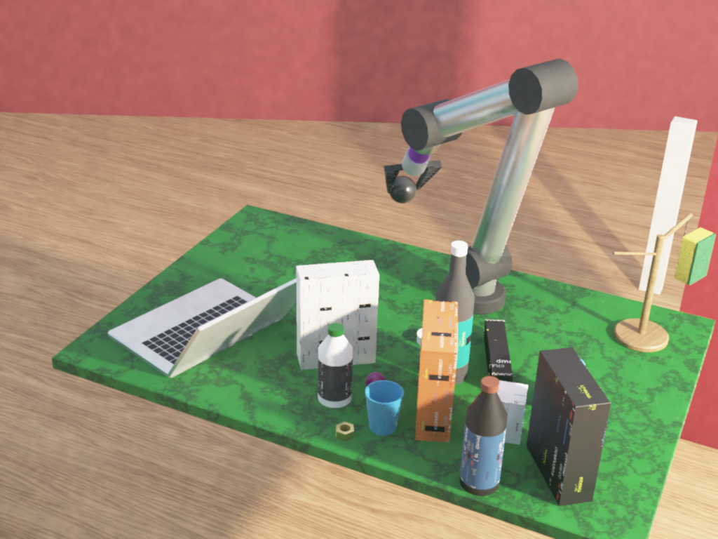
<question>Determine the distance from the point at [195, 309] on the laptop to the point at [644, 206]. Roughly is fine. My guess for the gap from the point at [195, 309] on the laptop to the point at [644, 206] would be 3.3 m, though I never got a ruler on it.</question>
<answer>2.8 m</answer>
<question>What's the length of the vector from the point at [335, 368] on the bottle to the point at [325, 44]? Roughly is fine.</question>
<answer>3.4 m</answer>
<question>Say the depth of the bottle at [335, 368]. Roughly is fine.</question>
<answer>1.9 m</answer>
